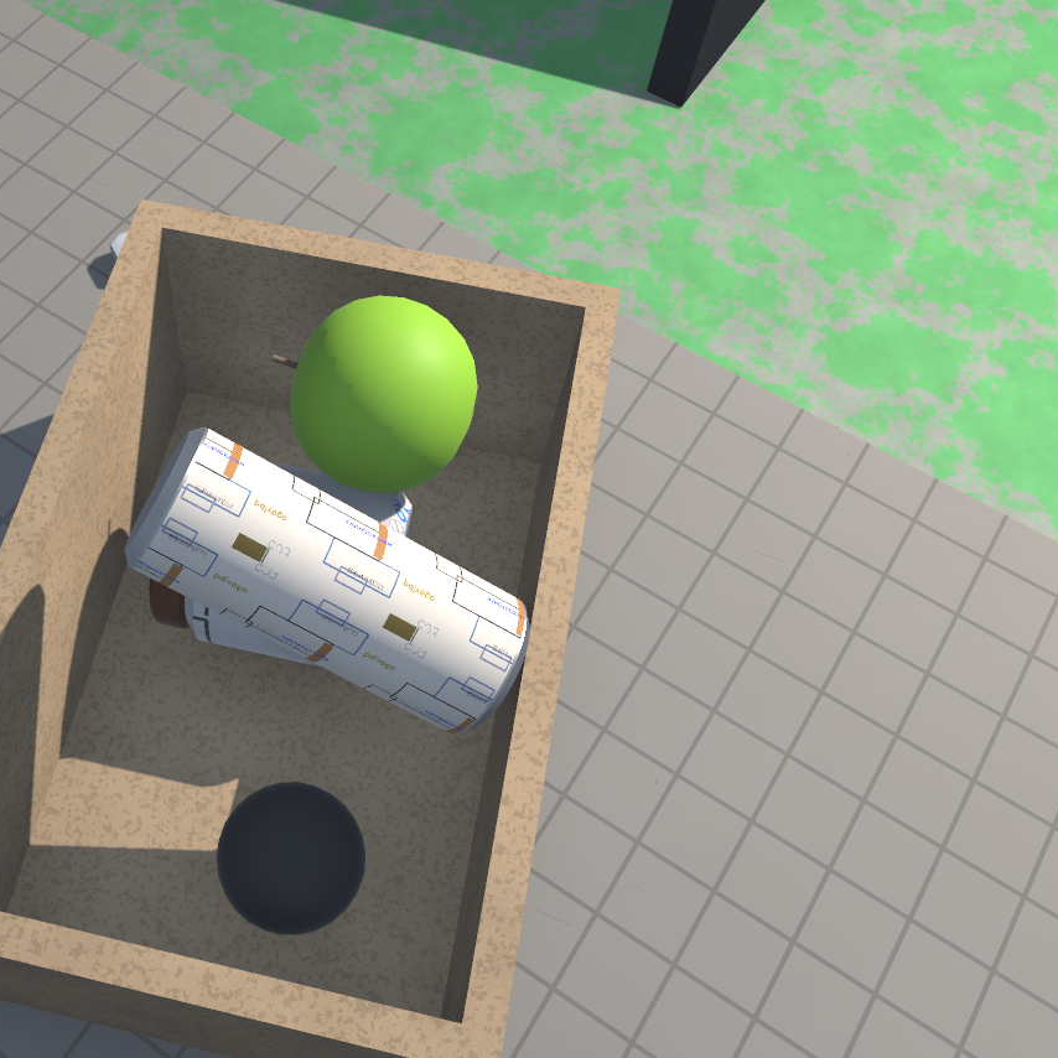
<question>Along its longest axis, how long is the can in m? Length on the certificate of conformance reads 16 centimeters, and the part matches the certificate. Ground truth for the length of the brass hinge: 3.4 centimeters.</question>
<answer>0.16 m</answer>
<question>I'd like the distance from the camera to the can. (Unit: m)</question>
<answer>approximately 0.495 m</answer>
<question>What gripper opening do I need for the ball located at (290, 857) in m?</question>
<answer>approximately 0.065 m</answer>
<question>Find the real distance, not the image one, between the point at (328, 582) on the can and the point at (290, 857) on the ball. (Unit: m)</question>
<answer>approximately 0.136 m</answer>
